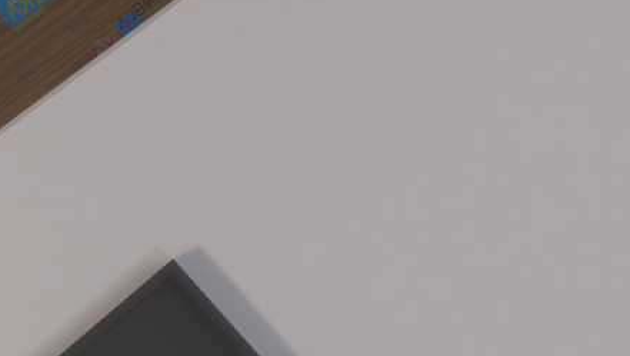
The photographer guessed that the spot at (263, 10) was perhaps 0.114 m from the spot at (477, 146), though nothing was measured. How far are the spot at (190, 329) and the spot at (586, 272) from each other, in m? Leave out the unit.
0.147
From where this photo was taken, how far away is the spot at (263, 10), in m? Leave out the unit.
0.289
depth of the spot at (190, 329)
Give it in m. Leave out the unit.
0.295
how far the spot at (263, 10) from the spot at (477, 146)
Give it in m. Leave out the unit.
0.09
